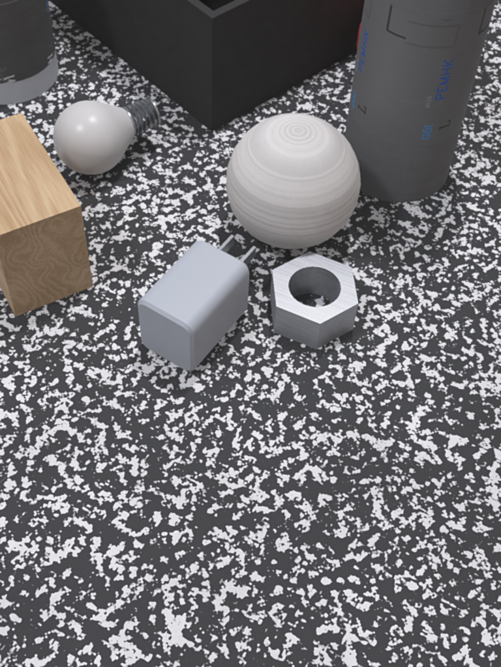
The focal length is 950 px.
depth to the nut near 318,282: 18.2 inches
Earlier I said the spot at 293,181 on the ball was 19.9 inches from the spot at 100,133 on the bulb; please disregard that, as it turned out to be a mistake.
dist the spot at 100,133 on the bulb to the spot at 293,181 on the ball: 4.5 inches
